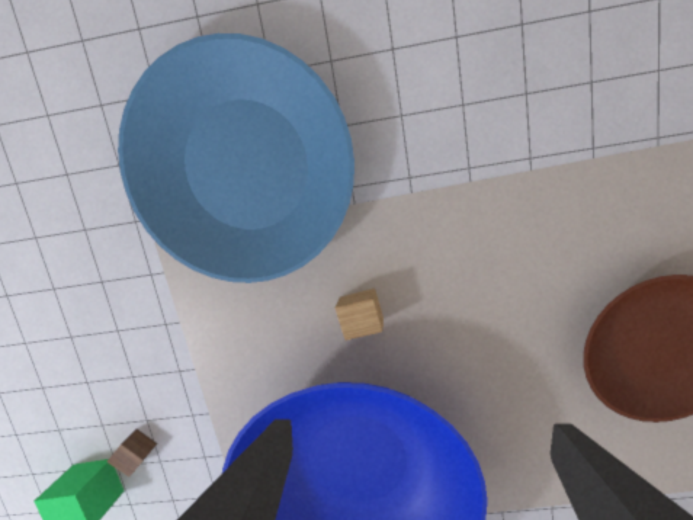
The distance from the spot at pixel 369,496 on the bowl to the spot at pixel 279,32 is 33.8 centimeters.
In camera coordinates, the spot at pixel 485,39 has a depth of 26.2 centimeters.
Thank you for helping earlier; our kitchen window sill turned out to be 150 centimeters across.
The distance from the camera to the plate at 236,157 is 29 centimeters.
